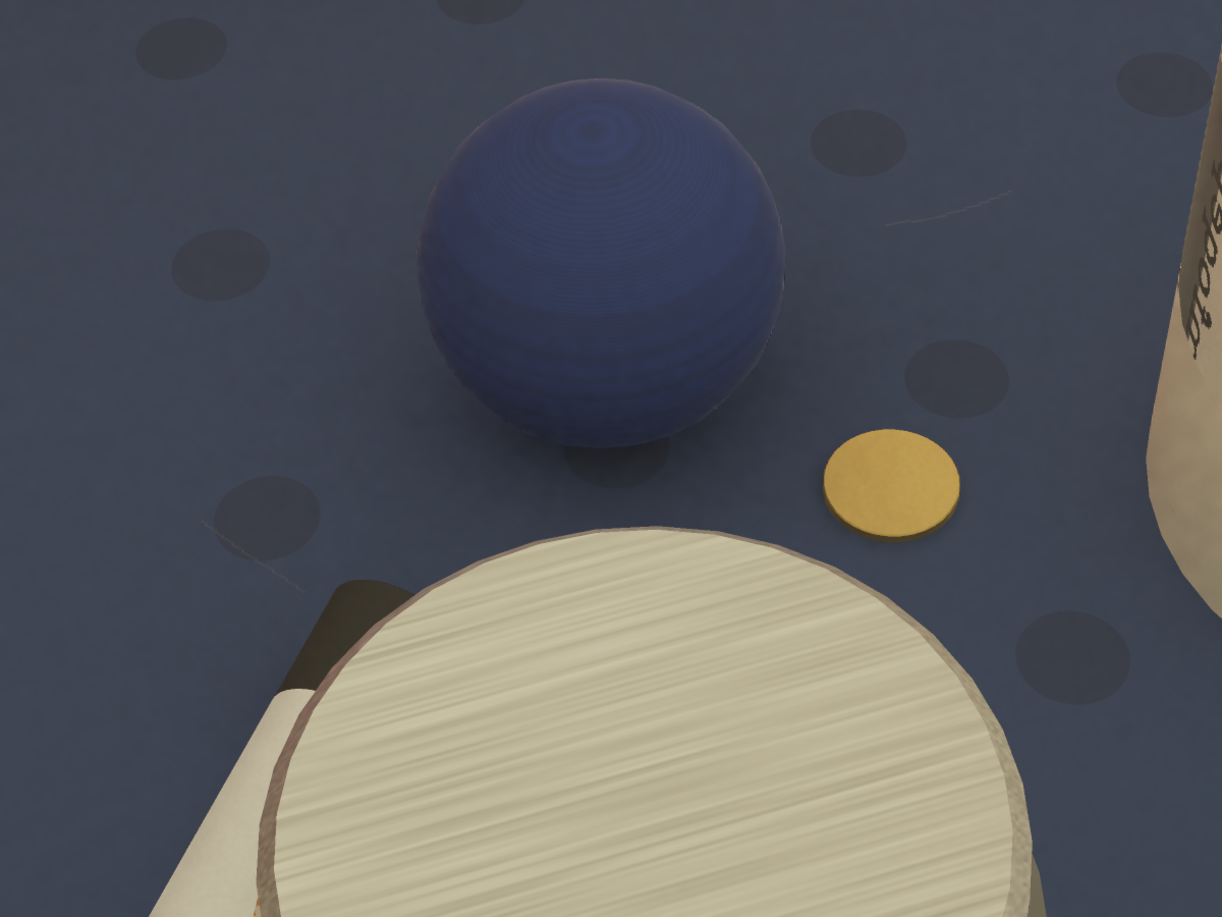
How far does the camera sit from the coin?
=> About 40.4 centimetres
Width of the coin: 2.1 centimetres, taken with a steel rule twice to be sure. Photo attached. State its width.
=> 2.1 centimetres
